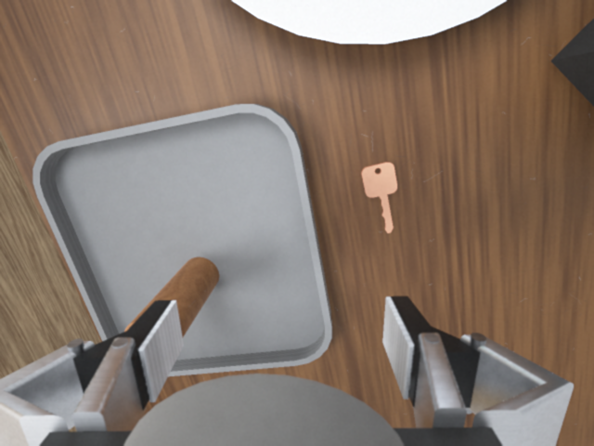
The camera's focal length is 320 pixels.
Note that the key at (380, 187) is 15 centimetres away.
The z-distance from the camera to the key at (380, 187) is 15 centimetres.
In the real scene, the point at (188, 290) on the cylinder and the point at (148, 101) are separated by 9 centimetres, point to point.
